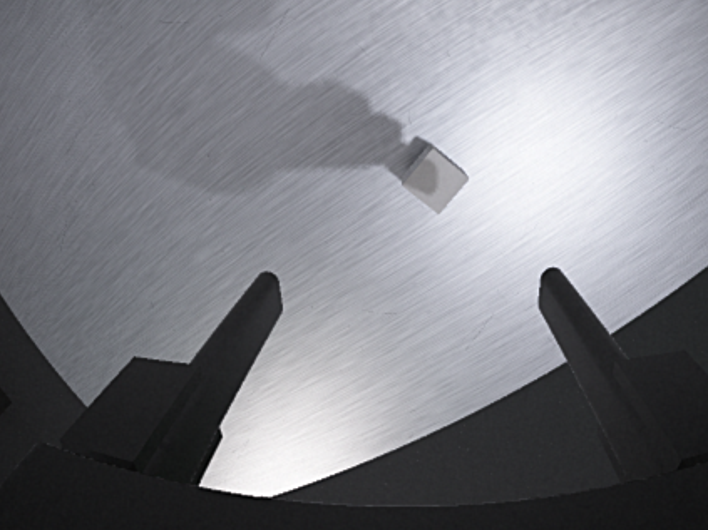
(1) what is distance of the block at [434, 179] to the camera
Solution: It's roughly 228 mm from the lens.
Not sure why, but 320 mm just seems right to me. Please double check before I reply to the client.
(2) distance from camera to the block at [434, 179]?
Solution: Roughly 228 mm.
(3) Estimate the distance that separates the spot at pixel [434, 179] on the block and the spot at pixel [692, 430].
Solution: It's about 189 mm.
